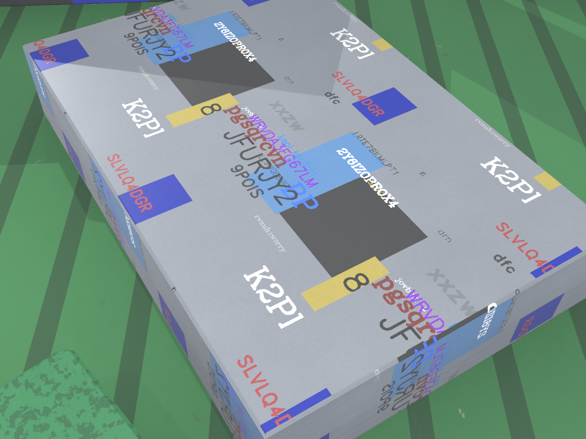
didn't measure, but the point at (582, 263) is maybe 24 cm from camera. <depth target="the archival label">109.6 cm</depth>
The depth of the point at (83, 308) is 20 cm.
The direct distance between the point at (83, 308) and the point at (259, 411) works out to 7.7 cm.
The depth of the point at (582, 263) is 18 cm.
